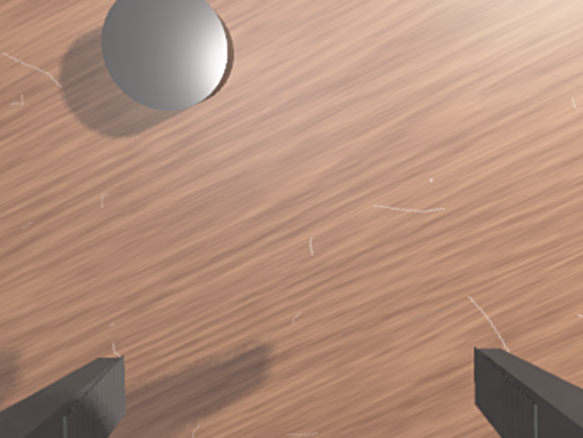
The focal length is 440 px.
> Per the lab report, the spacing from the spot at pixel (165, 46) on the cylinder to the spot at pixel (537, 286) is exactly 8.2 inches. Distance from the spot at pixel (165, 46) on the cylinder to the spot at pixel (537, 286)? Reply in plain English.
It comes to 8.2 inches.
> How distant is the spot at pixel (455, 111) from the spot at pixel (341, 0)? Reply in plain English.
Straight line: 2.8 inches.
